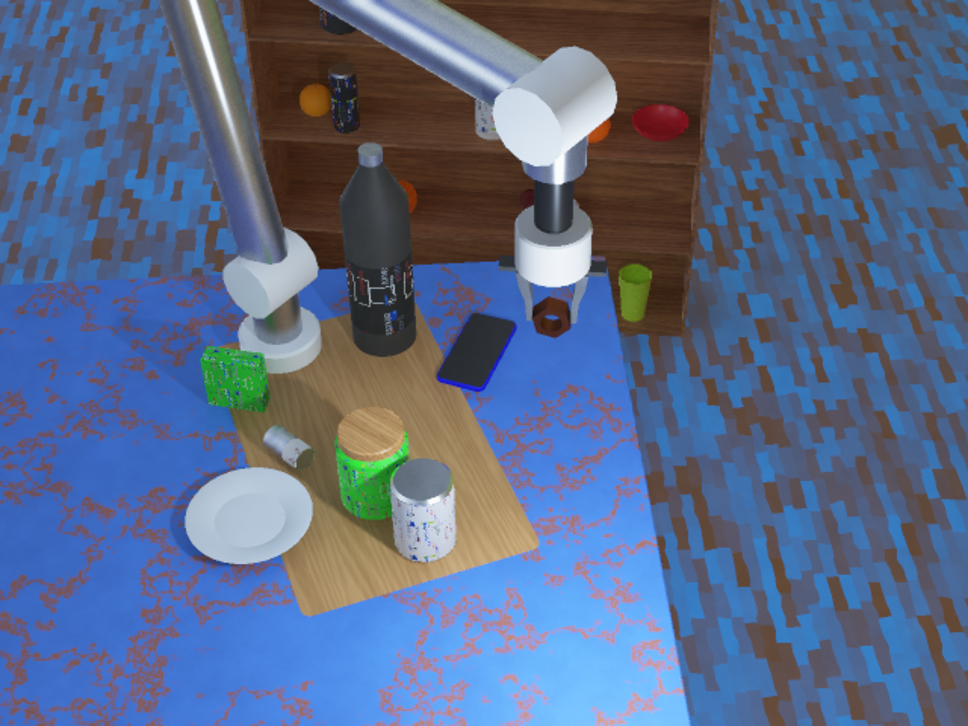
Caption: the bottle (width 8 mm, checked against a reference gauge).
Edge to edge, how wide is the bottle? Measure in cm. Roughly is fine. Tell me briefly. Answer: Roughly 8 cm. The 8 mm figure must have the wrong number or unit.
